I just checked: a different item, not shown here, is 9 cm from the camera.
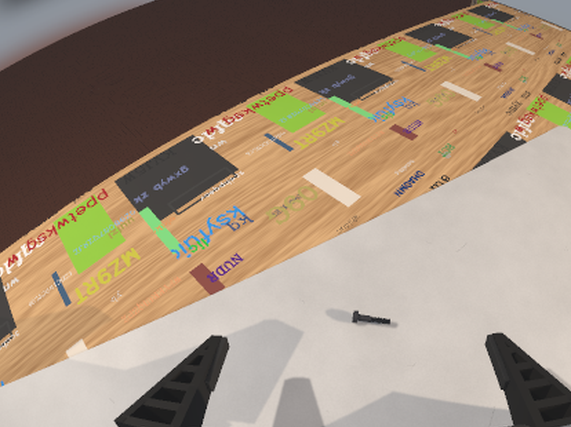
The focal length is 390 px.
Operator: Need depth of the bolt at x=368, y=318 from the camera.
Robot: 16.3 cm
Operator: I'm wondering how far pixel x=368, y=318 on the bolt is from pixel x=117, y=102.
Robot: 246.9 cm
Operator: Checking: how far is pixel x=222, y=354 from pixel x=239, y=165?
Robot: 14.3 cm
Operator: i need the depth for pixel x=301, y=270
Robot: 18.9 cm
